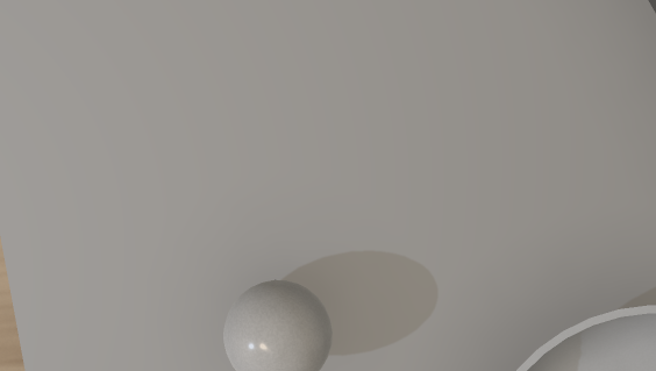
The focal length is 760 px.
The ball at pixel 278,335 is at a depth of 25.8 centimeters.
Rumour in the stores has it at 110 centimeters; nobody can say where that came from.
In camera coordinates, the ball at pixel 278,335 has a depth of 25.8 centimeters.
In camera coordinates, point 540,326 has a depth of 30 centimeters.
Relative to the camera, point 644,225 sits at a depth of 29.4 centimeters.
